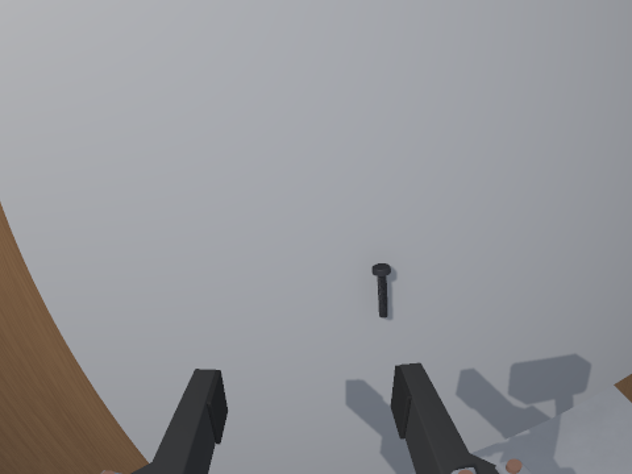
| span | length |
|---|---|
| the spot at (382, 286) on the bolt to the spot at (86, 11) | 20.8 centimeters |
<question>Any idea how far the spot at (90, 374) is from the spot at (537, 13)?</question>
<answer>I get 34 centimeters.</answer>
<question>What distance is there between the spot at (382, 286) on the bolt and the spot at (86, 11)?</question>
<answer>The stated value is 20.8 centimeters.</answer>
